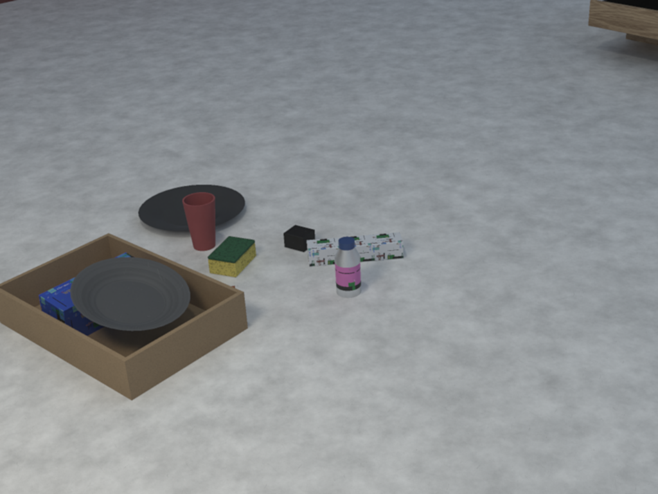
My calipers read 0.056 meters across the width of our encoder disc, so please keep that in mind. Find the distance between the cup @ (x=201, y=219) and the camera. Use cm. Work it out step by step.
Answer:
Real size ≈ 5.5 cm
Edge pixels: (187, 221), (215, 221)
Apparent size = 215 - 187 = 28 px
Focal length ≈ 950 px
Depth = focal length × real size / apparent size = 950 × 5.5 / 28 = 186.6 cm
